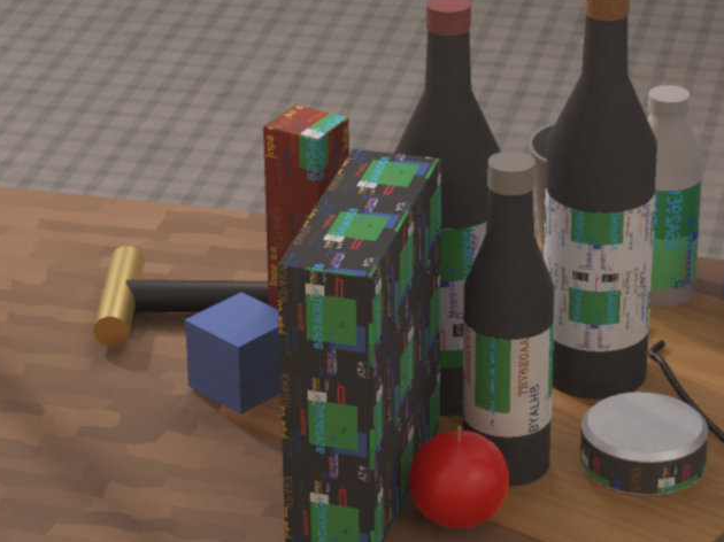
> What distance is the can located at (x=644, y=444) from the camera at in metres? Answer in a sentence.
The camera is 1.72 metres from the can located at (x=644, y=444).
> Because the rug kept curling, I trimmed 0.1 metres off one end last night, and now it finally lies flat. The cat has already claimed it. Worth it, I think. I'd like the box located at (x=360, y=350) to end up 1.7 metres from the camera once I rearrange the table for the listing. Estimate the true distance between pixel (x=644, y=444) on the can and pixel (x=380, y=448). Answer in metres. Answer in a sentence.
They're about 0.19 metres apart.
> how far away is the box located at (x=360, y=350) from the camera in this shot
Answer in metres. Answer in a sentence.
The box located at (x=360, y=350) sits about 1.59 metres away.
